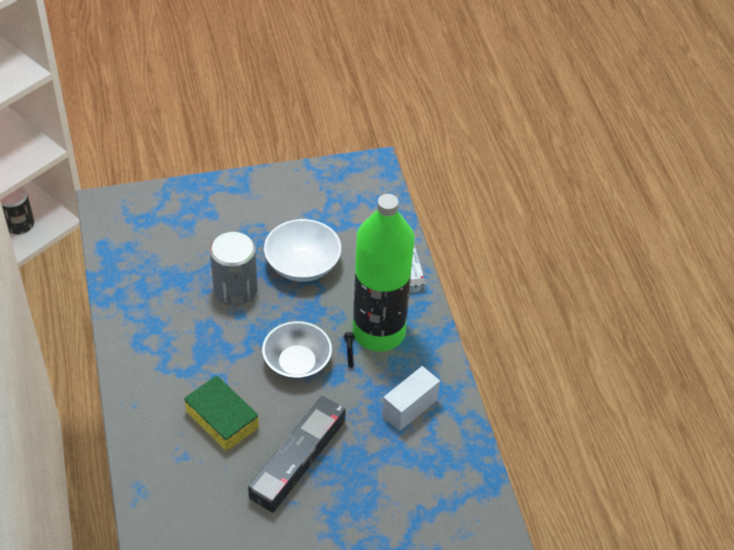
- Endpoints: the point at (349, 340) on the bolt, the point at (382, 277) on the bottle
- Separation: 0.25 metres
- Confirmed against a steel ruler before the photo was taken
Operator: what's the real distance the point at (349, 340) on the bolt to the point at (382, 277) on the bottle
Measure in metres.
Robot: Straight line: 0.25 m.
